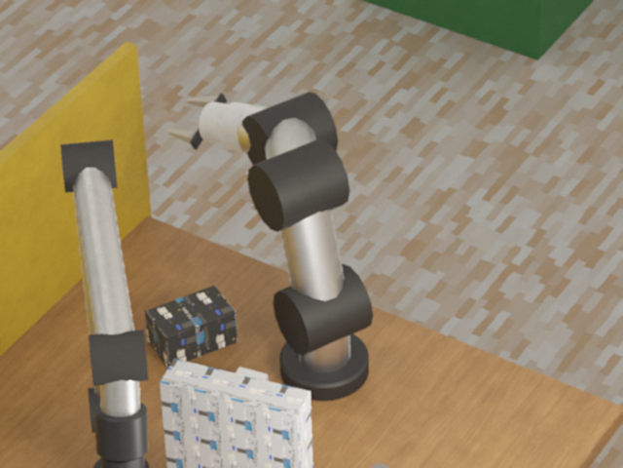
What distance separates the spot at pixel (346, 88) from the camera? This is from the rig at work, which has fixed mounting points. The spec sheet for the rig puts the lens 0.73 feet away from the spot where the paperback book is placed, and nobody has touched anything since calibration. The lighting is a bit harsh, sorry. roughly 18.2 feet
